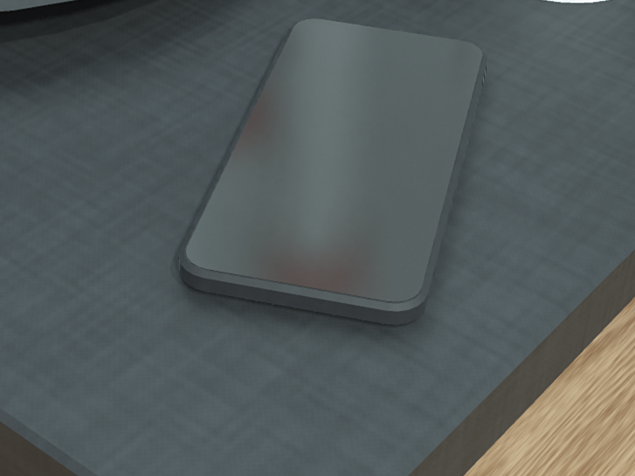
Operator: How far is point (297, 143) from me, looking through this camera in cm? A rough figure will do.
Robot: 43 cm
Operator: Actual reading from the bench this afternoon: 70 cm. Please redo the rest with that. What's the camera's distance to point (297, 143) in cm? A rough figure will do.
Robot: 70 cm
